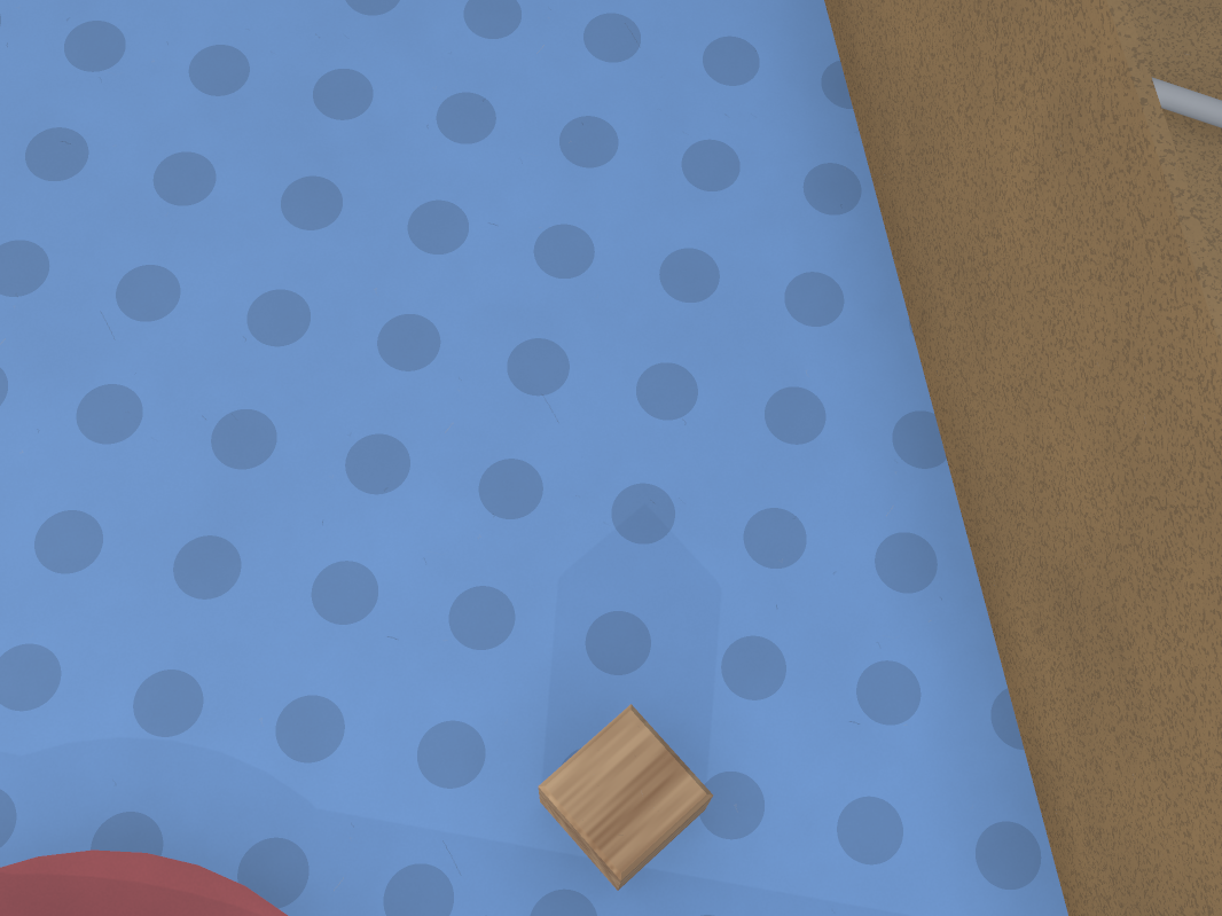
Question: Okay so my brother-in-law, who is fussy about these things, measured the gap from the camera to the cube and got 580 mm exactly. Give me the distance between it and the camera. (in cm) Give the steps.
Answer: Distance from the camera = 58.0 cm (your figure)
So the depth is 58.0 cm.
